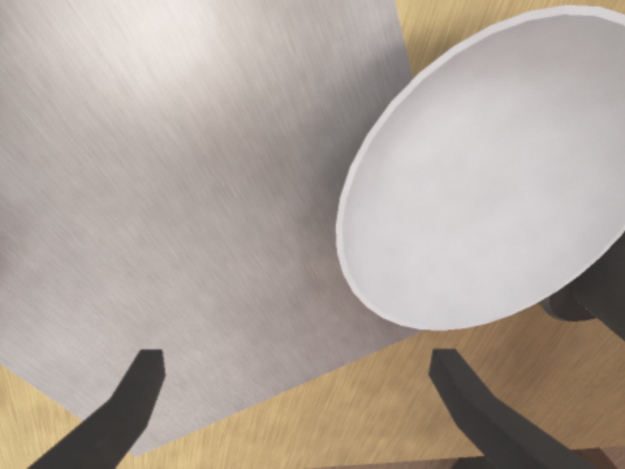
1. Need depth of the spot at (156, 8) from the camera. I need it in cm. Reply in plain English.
Maybe 15 cm.
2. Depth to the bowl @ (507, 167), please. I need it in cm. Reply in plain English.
23.1 cm or so.
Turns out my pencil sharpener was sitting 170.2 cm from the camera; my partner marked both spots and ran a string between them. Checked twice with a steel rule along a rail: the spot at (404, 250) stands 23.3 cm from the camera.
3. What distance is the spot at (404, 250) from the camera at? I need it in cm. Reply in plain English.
The camera is 23.3 cm from the spot at (404, 250).
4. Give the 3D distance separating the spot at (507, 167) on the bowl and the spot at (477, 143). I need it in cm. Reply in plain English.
It comes to 2.6 cm.
